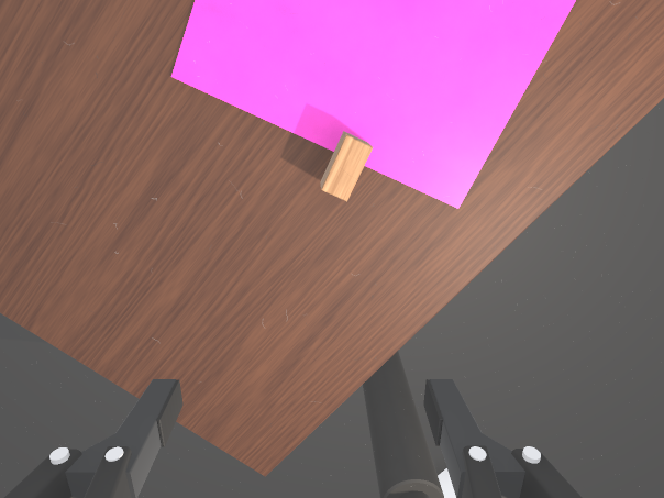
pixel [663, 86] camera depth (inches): 18.1
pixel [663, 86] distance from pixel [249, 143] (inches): 17.3
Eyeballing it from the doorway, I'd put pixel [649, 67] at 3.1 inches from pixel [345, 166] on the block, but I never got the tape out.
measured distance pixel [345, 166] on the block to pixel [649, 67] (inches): 13
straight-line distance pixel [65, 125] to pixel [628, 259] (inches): 64.4
